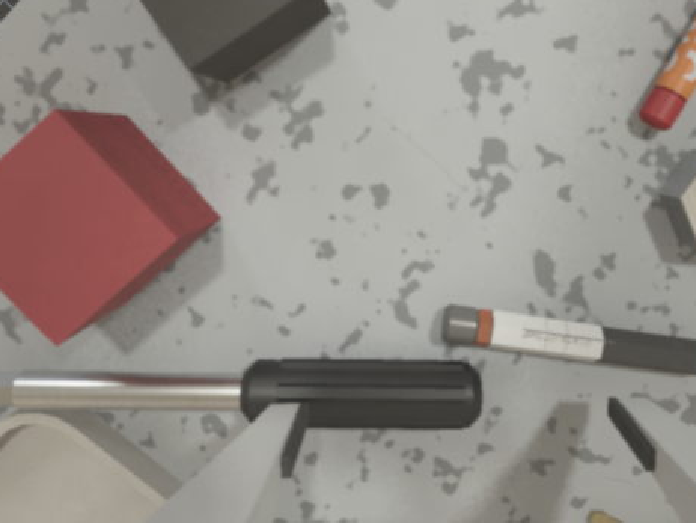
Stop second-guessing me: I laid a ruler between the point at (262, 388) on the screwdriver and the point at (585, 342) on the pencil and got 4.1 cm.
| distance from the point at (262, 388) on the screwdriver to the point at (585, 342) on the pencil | 4.1 cm |
